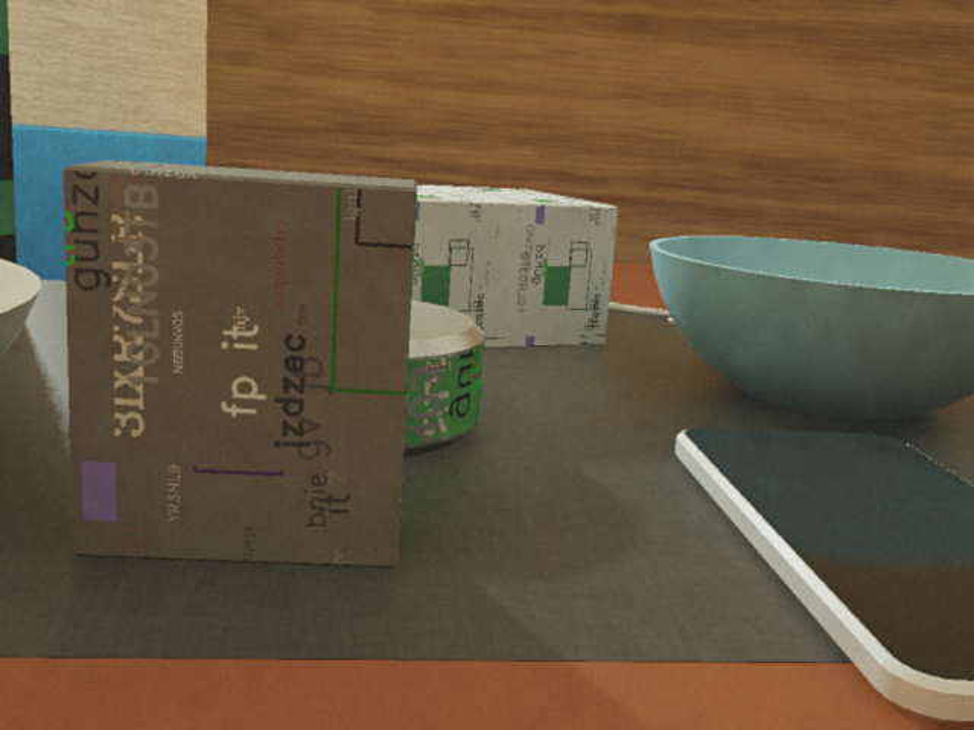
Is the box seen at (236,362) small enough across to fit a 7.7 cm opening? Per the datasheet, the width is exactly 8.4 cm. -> no
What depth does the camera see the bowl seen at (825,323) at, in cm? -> 41 cm
